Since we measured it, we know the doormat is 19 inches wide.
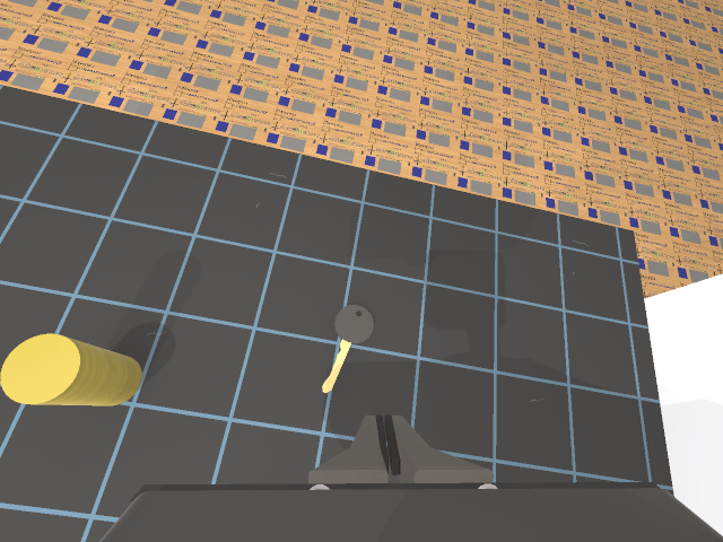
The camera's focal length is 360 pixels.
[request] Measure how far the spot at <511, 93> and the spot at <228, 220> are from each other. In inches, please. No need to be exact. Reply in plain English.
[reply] Taking depth into account, the spot at <511, 93> and the spot at <228, 220> are 64 inches apart.
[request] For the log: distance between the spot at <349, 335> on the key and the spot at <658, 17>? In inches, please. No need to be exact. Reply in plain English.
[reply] Measured in 3D, the distance from the spot at <349, 335> on the key to the spot at <658, 17> is 105 inches.
